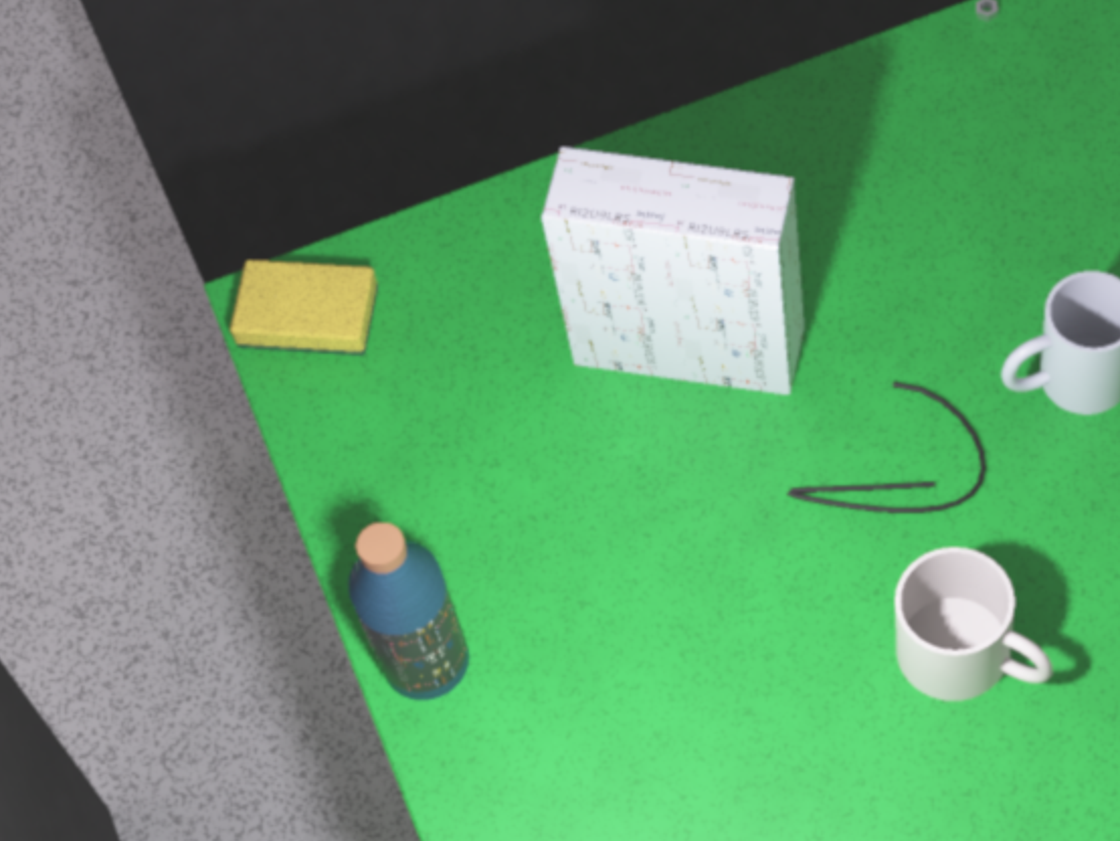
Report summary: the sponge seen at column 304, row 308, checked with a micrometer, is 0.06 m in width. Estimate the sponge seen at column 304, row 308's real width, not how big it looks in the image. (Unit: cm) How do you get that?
Real size ≈ 6.0 cm (given)
Answer: 6.0 cm
